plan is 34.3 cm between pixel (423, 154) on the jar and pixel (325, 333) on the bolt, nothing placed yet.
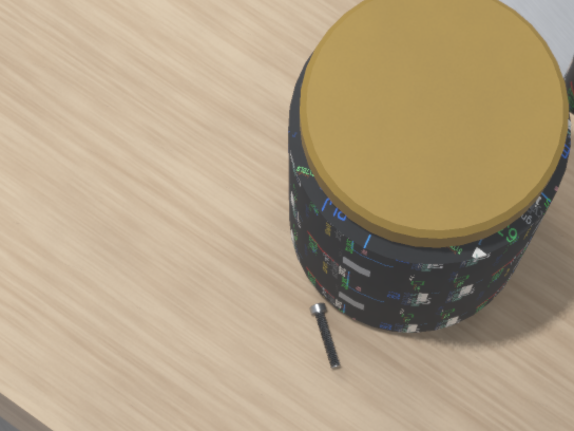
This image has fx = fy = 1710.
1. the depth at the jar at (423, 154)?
51.1 cm
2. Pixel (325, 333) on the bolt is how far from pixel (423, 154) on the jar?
13.3 cm
